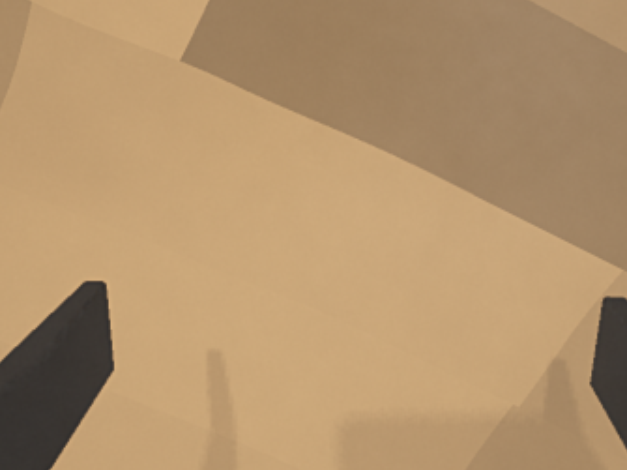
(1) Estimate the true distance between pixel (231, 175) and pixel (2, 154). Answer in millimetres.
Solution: It comes to 60mm.
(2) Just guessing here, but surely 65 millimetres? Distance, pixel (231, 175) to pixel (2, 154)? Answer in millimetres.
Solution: 60mm or so.
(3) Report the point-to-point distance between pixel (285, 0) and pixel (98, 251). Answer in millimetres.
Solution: 85mm or so.
